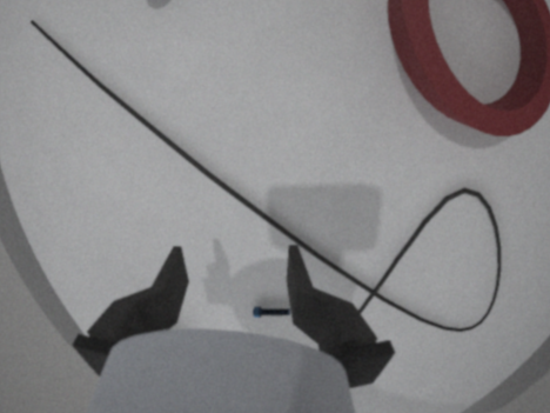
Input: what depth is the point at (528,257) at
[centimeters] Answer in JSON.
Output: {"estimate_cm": 13.1}
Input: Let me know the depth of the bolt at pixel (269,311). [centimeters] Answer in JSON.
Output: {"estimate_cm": 18.3}
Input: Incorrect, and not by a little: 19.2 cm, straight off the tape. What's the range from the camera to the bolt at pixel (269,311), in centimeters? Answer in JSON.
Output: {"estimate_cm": 19.2}
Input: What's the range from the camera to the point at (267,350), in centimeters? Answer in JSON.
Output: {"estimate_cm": 4.5}
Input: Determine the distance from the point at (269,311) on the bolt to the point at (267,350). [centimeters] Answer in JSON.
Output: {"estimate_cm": 15.7}
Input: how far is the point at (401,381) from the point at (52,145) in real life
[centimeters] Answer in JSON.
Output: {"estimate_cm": 46.5}
